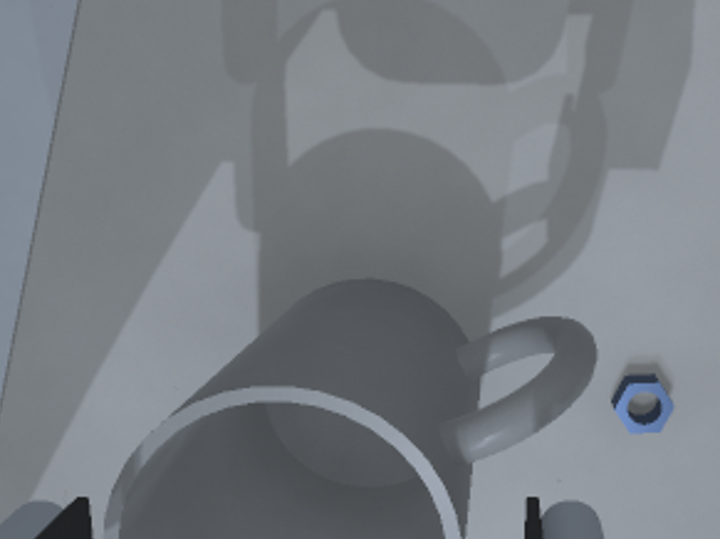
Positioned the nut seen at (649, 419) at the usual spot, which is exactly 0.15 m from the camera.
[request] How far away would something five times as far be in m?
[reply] 0.75 m
